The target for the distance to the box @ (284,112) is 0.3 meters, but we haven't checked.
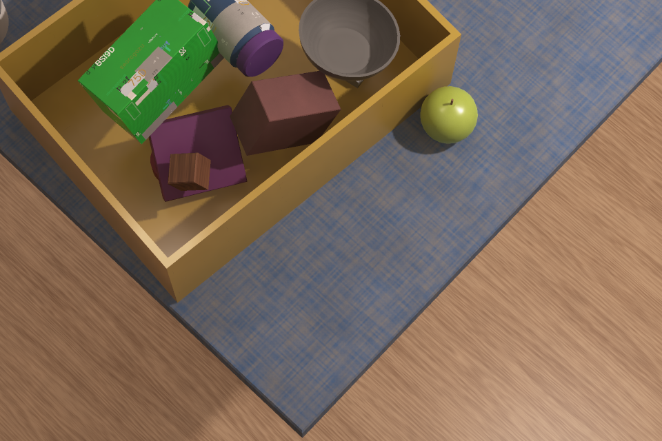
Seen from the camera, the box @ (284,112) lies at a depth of 1.4 meters.
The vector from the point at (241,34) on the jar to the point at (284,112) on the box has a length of 0.1 meters.
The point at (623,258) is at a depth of 2.5 meters.
